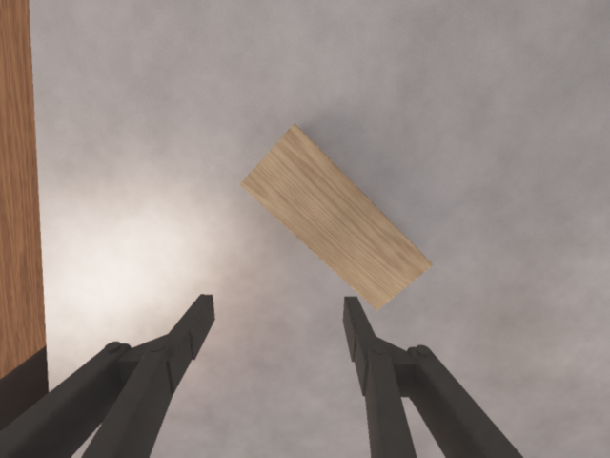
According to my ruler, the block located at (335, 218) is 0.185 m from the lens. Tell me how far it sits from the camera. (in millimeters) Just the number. 185
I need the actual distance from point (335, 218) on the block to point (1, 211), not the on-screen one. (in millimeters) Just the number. 1557
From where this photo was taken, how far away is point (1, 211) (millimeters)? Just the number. 1118
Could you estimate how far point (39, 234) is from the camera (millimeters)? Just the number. 1142
